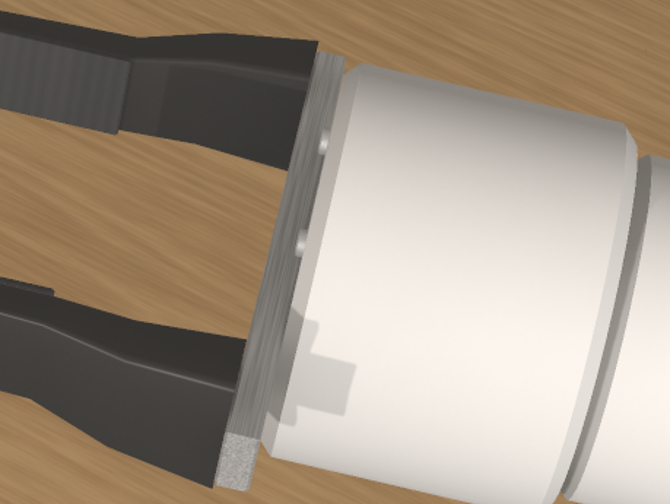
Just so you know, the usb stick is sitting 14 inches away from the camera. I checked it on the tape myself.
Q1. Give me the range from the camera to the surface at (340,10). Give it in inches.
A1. About 83.2 inches

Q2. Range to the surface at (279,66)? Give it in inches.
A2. About 24 inches

